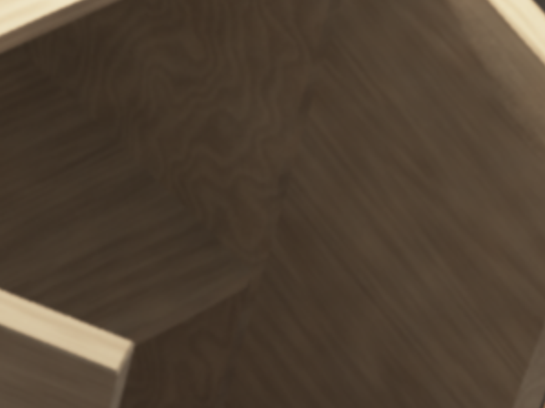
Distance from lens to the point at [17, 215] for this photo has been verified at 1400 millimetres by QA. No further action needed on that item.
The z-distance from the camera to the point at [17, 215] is 1400 millimetres.
